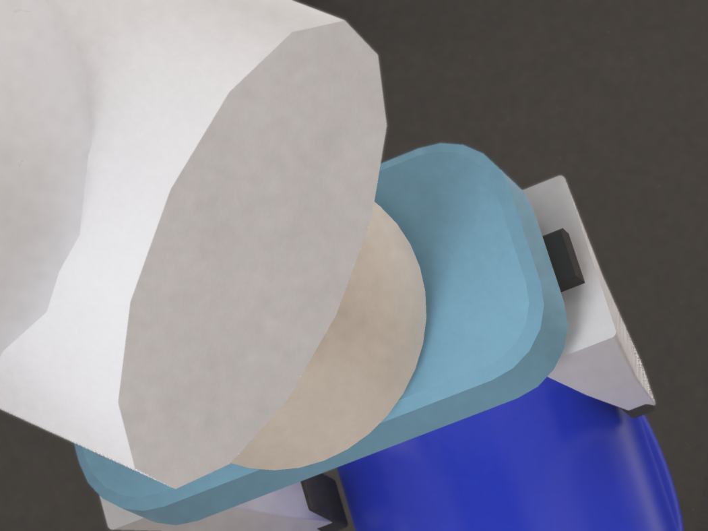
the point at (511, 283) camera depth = 66 centimeters
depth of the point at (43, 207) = 49.3 centimeters
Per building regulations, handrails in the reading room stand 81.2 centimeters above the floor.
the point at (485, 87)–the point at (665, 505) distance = 187.3 centimeters
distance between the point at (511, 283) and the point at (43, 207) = 18.7 centimeters
